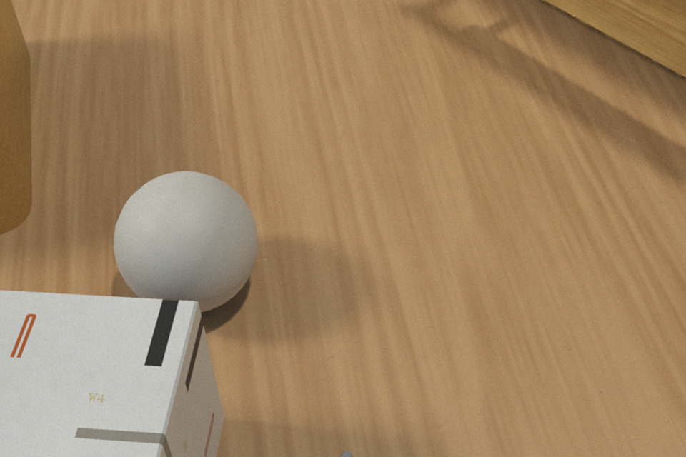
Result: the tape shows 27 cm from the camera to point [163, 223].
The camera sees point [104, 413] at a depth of 21.1 cm.
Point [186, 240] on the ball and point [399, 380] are 7.7 cm apart.
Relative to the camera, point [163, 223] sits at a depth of 27 cm.
